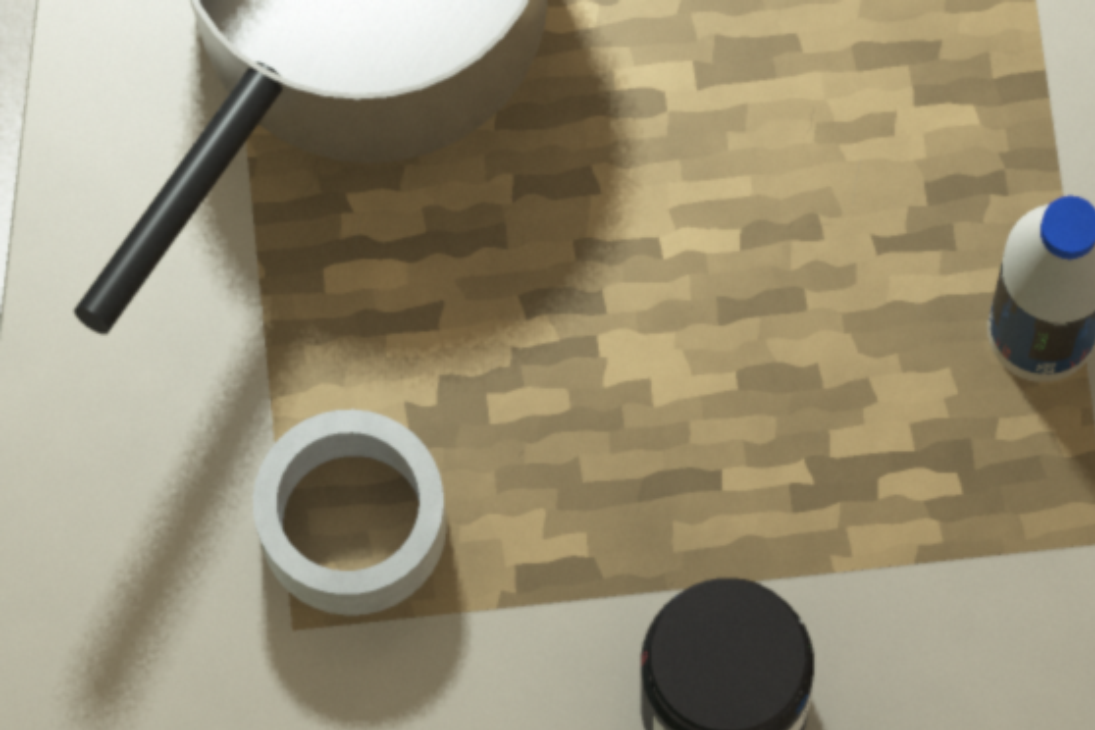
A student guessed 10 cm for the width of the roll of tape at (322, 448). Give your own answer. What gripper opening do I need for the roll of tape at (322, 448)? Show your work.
Distance from the camera ≈ 264.2 cm
Endpoints: (254, 512), (444, 512)
Span in the image = 444 - 254 = 190 px
Focal length ≈ 5000 px
True span = distance from the camera · span in the image / focal length = 264.2 · 190 / 5000 = 10.0 cm
